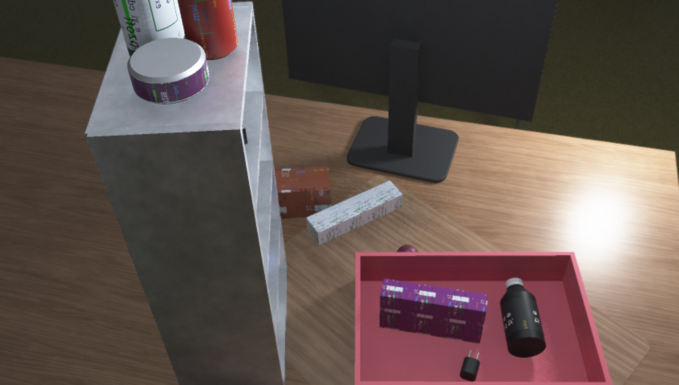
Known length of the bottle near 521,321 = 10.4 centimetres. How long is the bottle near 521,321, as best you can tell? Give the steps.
True size: about 10.4 cm (as stated)
There's nothing to calculate: the length is 10.4 cm.
